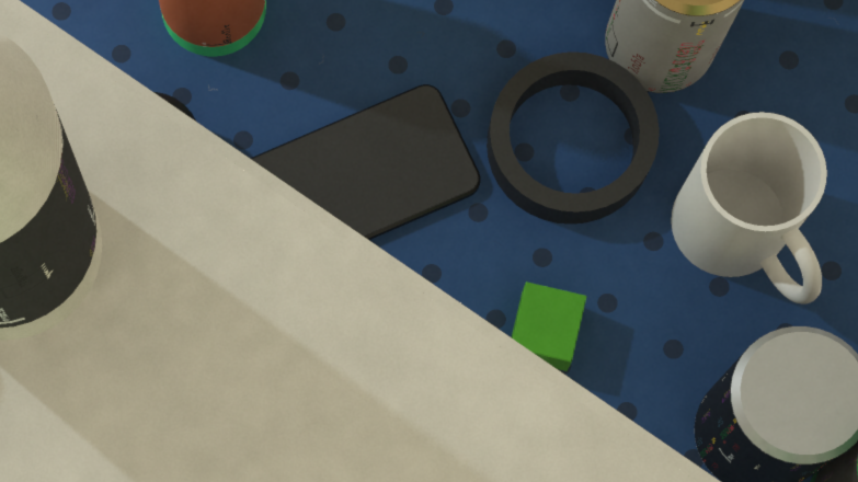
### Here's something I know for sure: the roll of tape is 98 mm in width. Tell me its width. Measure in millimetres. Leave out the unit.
98

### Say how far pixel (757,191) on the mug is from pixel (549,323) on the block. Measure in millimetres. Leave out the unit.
154

